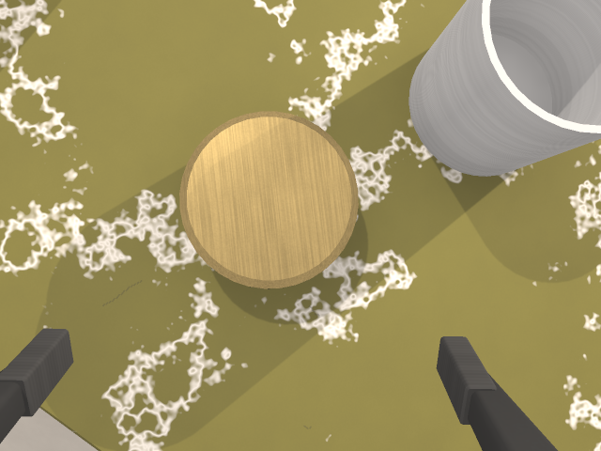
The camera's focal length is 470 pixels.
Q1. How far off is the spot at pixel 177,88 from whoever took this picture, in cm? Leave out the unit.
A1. 25.5

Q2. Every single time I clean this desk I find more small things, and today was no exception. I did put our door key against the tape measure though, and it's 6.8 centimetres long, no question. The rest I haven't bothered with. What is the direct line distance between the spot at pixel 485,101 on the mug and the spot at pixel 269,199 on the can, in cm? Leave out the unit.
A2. 10.1

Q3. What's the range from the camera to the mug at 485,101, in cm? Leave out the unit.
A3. 18.9

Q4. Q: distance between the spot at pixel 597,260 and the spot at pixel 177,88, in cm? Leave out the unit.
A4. 25.3

